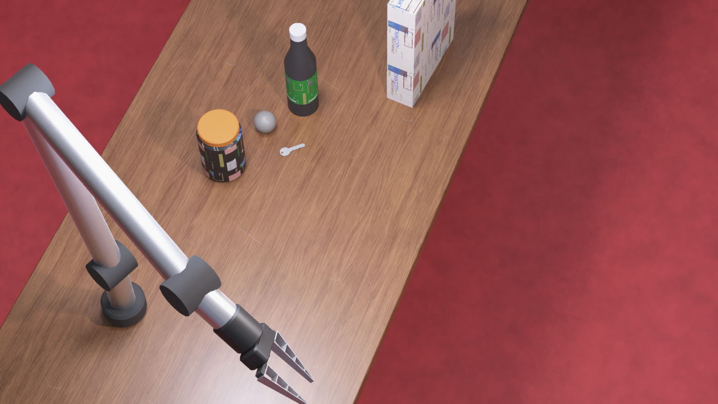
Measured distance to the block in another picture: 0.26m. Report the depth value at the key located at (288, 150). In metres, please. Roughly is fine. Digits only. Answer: 2.8
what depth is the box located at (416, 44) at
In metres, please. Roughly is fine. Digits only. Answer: 2.7
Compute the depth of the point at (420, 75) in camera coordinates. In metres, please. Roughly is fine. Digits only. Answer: 2.8
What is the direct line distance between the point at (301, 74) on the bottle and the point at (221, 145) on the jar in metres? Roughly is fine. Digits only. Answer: 0.2
